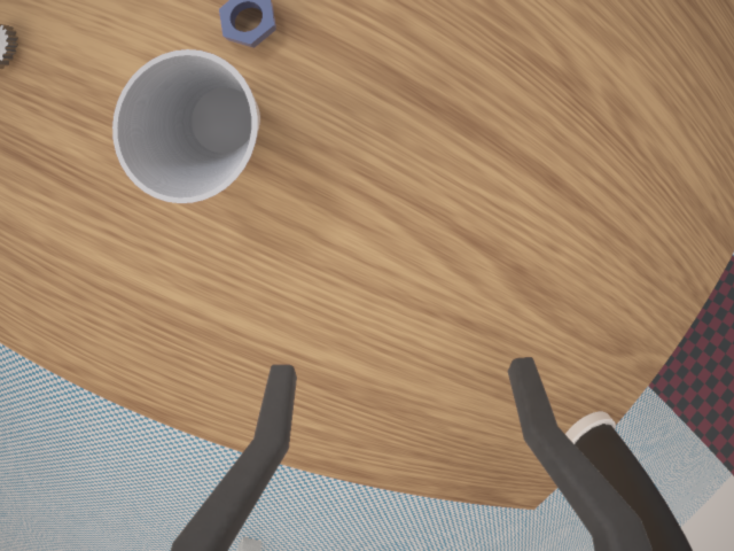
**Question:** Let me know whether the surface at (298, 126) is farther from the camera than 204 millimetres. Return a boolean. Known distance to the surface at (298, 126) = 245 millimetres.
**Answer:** True

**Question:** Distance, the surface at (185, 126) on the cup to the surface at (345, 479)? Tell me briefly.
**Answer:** 350 millimetres

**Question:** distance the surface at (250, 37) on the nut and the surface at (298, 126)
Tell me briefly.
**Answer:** 66 millimetres

